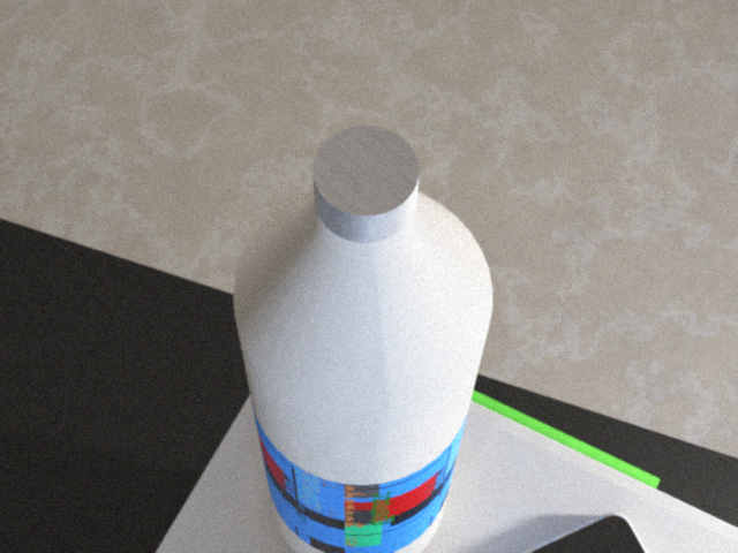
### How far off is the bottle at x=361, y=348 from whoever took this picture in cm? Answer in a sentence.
The depth of the bottle at x=361, y=348 is 37.9cm.

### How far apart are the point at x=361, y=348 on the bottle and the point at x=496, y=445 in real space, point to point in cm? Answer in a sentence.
The 3D distance between the point at x=361, y=348 on the bottle and the point at x=496, y=445 comes to 27.2cm.

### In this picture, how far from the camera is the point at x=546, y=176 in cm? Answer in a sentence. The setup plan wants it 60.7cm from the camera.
The point at x=546, y=176 has a depth from the camera of 189.9cm.

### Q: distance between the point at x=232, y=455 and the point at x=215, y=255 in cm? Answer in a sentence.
The 3D distance between the point at x=232, y=455 and the point at x=215, y=255 comes to 121.7cm.

